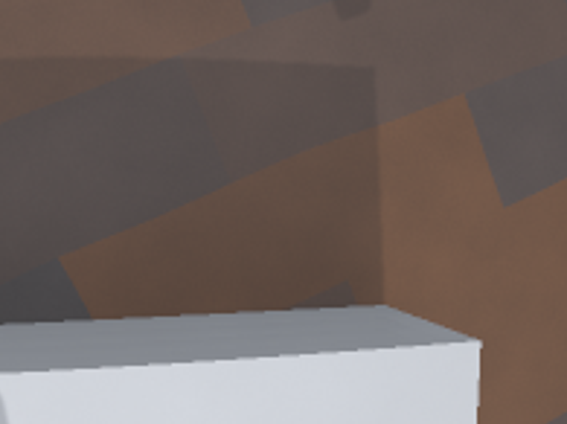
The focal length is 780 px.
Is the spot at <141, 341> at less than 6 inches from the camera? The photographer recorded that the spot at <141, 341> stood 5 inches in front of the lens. yes
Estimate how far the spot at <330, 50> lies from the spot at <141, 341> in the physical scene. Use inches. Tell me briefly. 3 inches
